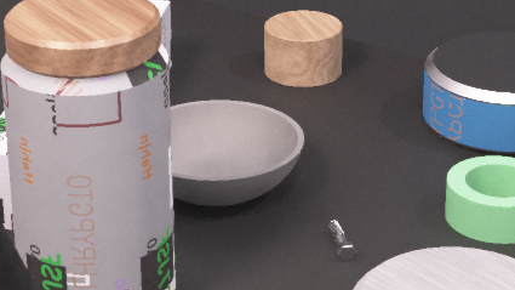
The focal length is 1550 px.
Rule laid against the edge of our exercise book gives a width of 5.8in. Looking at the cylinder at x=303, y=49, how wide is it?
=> 1.6in
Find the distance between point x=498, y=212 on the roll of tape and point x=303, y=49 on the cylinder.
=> 7.3in
